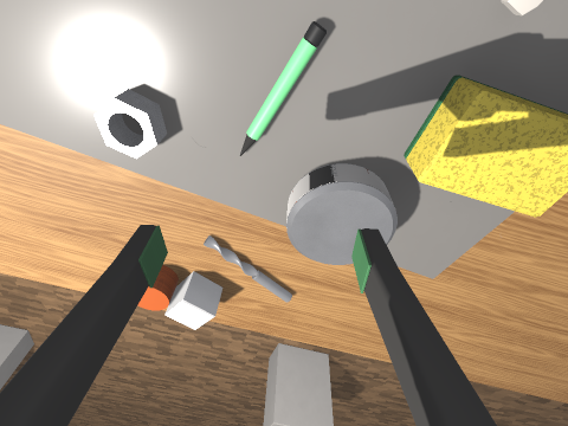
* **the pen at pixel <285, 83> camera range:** 18.6 centimetres
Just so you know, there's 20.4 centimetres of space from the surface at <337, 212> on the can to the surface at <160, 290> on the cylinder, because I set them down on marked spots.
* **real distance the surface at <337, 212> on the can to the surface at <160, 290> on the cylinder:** 20.4 centimetres
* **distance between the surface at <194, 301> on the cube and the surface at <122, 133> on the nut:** 17.7 centimetres
